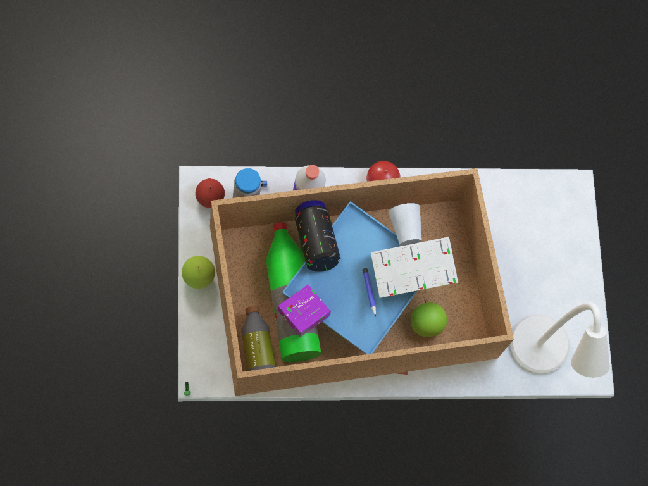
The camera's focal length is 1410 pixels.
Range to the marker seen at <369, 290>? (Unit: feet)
Approx. 10.1 ft
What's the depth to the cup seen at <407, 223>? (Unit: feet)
Approx. 10.1 ft
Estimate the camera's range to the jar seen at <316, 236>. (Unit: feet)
Approx. 10.1 ft
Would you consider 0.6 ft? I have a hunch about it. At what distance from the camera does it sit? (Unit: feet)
Approx. 10.1 ft
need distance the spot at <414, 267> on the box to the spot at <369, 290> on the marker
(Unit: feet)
Approx. 0.4 ft
